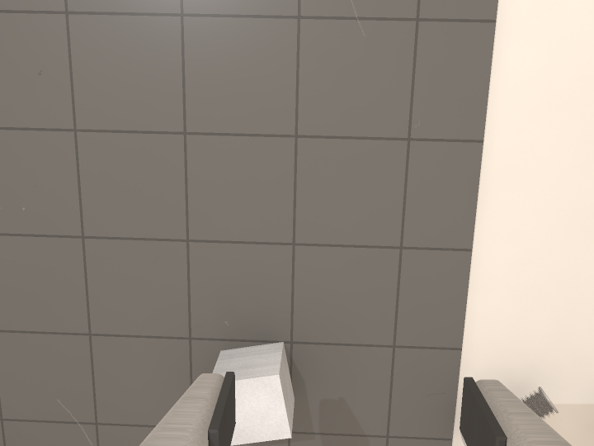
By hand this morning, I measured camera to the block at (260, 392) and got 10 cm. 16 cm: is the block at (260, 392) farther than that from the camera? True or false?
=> false
